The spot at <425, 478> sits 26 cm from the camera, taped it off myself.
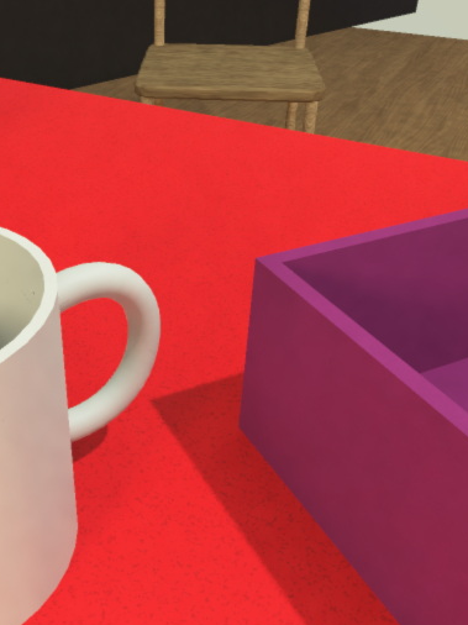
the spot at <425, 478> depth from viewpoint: 26 cm
